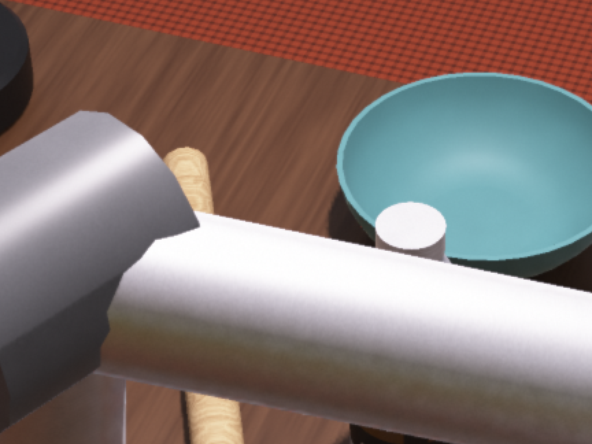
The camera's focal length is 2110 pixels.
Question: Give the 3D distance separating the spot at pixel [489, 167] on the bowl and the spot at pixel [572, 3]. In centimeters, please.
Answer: about 148.7 cm

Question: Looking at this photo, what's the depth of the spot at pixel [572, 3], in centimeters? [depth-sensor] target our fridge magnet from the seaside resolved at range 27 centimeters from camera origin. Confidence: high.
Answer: about 258.8 cm

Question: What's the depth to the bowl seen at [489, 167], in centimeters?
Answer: about 113.9 cm

